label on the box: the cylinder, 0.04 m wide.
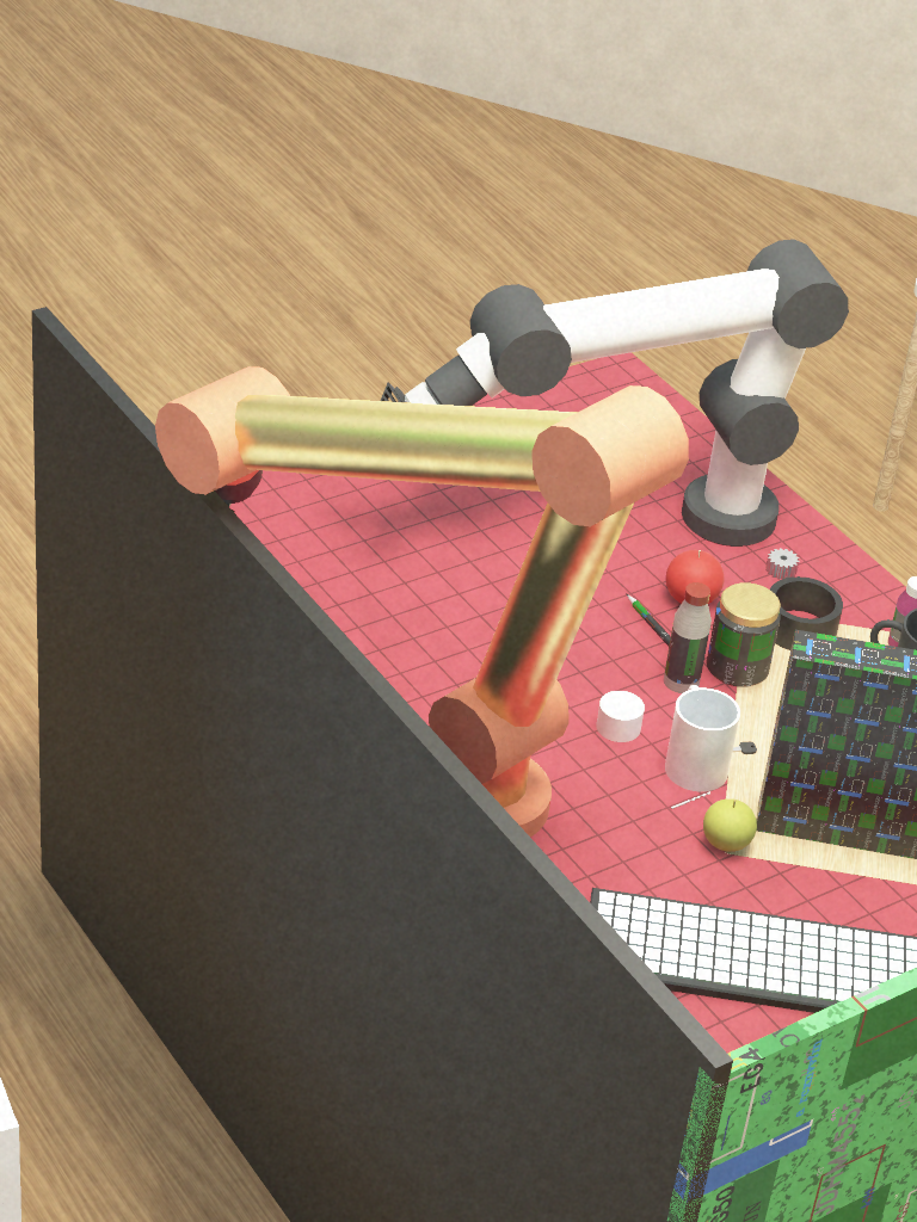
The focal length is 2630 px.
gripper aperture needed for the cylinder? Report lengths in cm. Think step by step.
Actual size = 4.0 cm (your figure)
There's nothing to calculate: the width is 4.0 cm.
